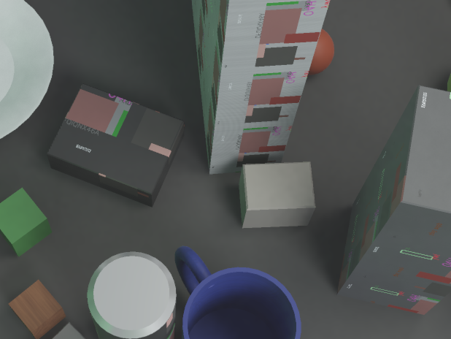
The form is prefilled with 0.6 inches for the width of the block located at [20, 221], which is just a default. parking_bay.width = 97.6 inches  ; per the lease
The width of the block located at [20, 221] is 1.3 inches.
